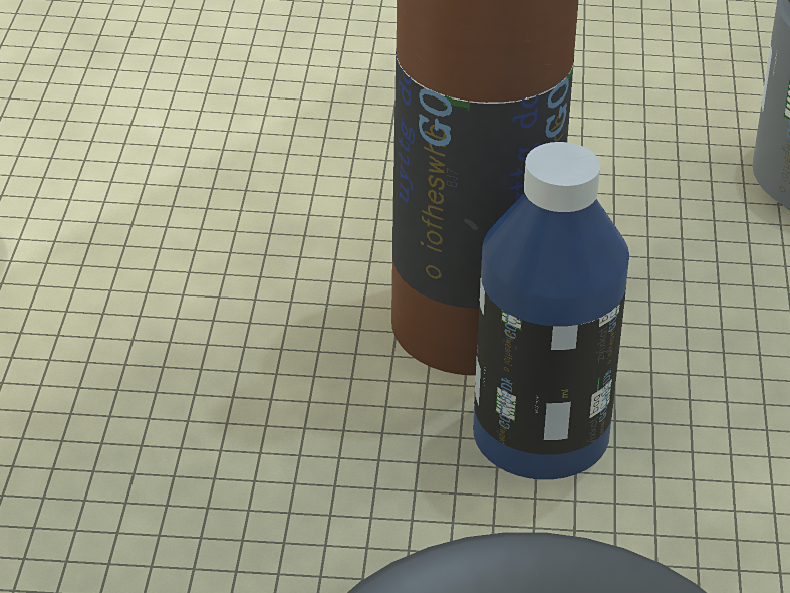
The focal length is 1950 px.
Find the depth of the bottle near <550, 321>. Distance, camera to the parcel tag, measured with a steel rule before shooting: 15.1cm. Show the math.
True span ≈ 5.9 cm
Opposite edges: (479, 306), (623, 315)
Span in pixels = √((623 − 479)² + (315 − 306)²) = 144 px
Distance from the camera = focal length × true span / span in pixels = 1950 × 5.9 / 144 = 79.9 cm
